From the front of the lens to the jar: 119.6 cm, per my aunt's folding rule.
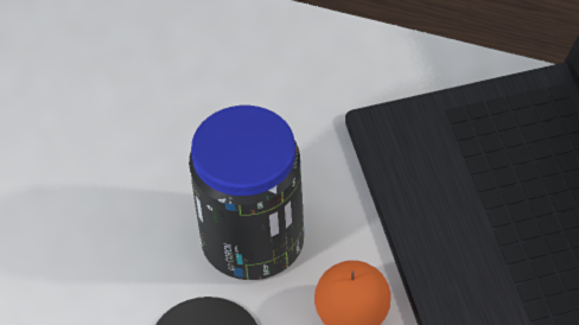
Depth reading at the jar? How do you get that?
Depth ≈ 119.6 cm (from the question)
Answer: 119.6 cm
